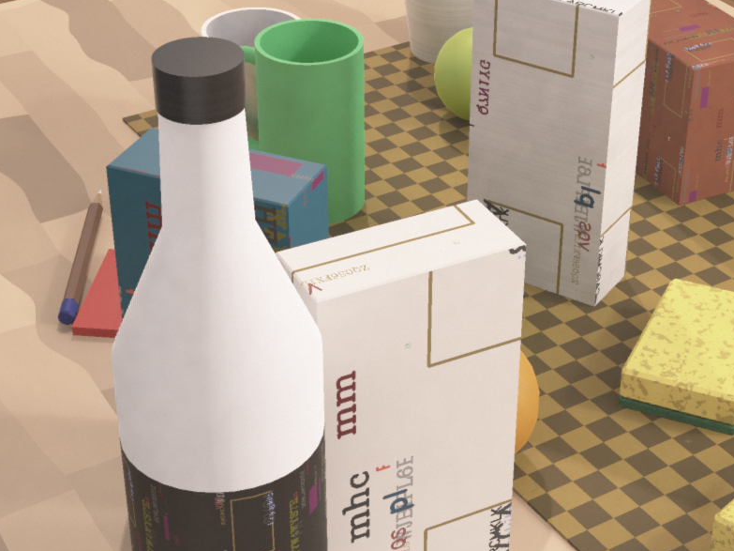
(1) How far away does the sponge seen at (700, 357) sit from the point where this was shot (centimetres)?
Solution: 85.6 cm
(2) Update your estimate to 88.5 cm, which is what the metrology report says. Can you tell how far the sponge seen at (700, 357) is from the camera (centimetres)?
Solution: 88.5 cm
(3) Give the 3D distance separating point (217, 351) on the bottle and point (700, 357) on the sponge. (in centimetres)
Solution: 38.8 cm
